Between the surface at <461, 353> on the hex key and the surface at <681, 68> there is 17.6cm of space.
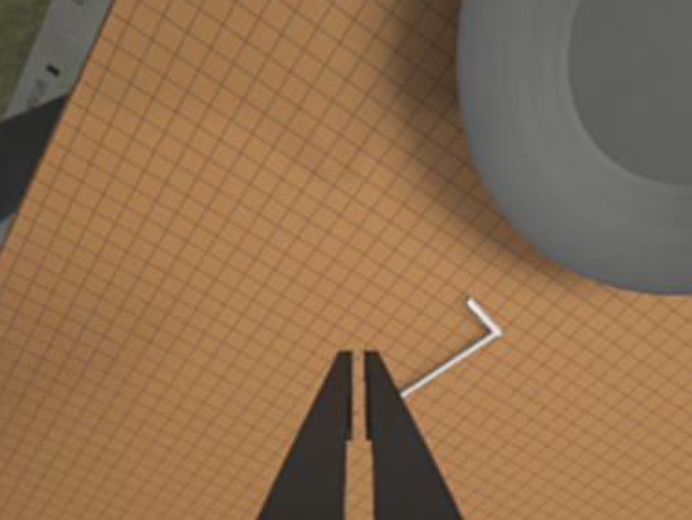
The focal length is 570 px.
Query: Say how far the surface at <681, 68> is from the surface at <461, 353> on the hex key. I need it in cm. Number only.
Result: 17.6
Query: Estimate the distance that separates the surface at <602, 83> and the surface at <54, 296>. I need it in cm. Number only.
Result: 29.5
